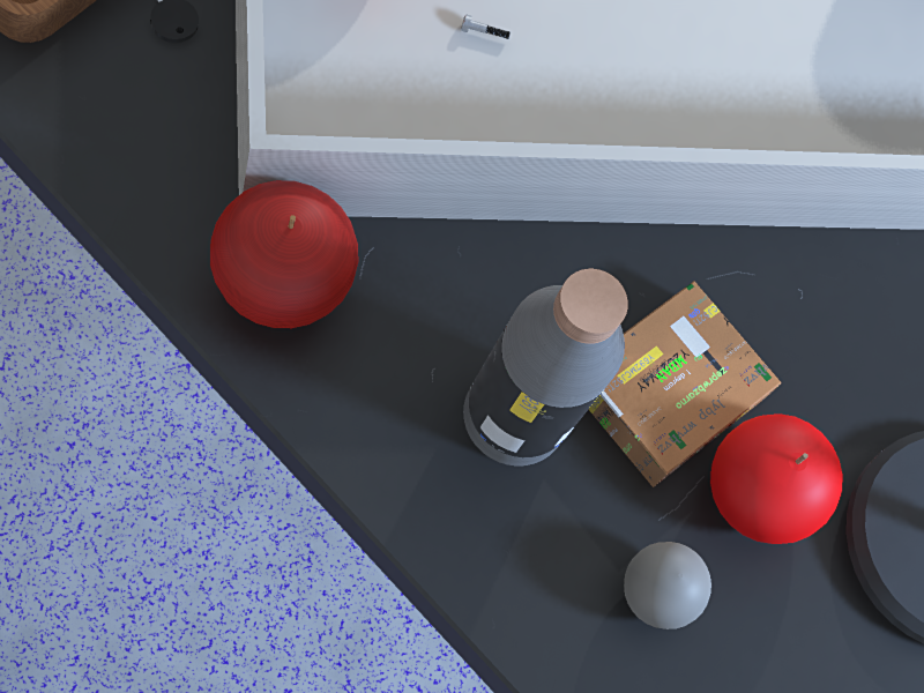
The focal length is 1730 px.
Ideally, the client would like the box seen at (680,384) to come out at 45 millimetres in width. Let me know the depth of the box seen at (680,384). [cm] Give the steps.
Actual size ≈ 8.7 cm
Edge pixels: (611, 434), (736, 330)
Apparent size = √((736 - 611)² + (434 - 330)²) = 163 px
Distance from the camera = focal length × actual size / apparent size = 1730 × 8.7 / 163 = 92.3 cm
